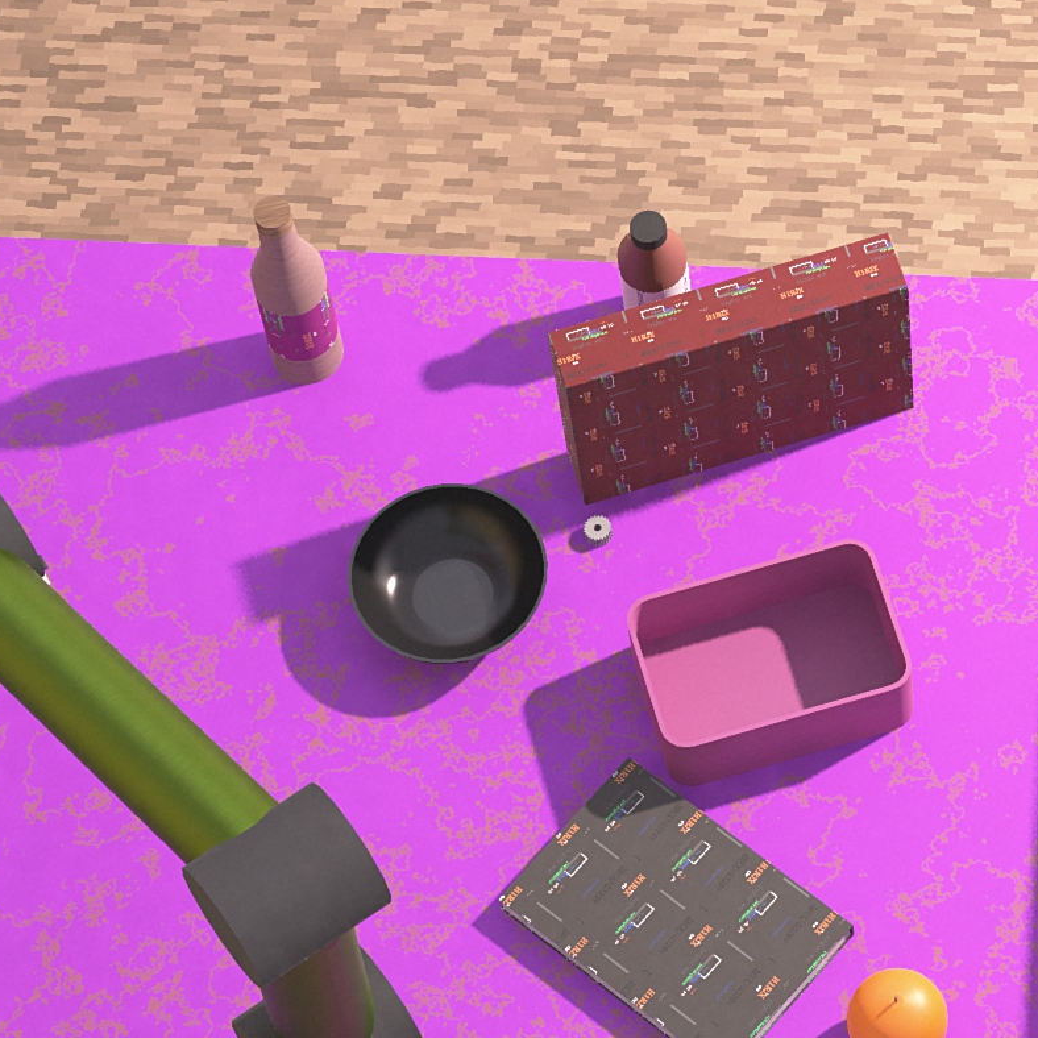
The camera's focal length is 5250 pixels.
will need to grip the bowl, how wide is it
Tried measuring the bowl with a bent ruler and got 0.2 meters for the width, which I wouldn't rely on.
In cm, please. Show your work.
Distance from the camera ≈ 424.4 cm
Edge pixels: (348, 573), (547, 573)
Apparent size = 547 − 348 = 199 px
Real size = distance from the camera × apparent size / focal length = 424.4 × 199 / 5250 = 16.1 cm
